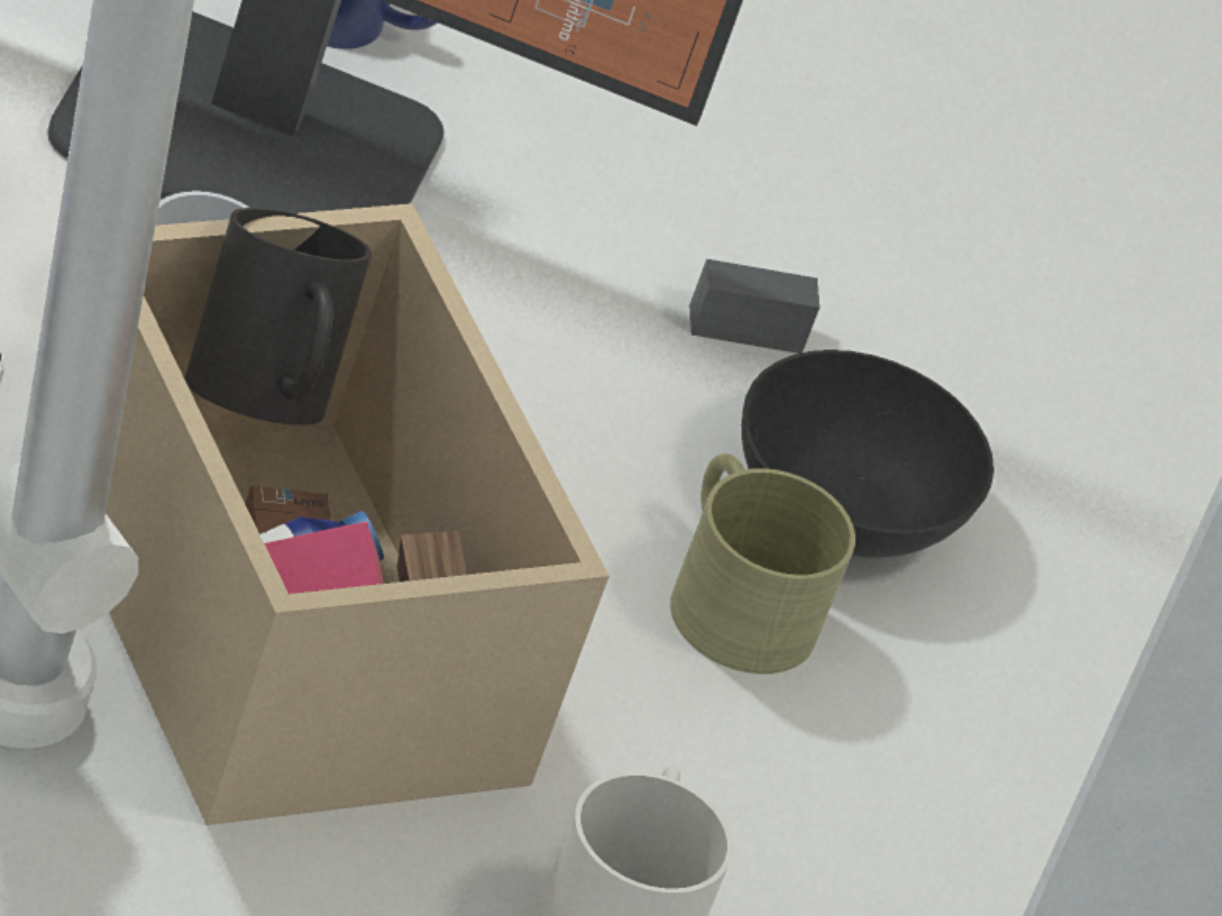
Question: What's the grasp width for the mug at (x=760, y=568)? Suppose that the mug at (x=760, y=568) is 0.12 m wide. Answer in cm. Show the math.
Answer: True size ≈ 12.0 cm, as given
Answer: 12.0 cm
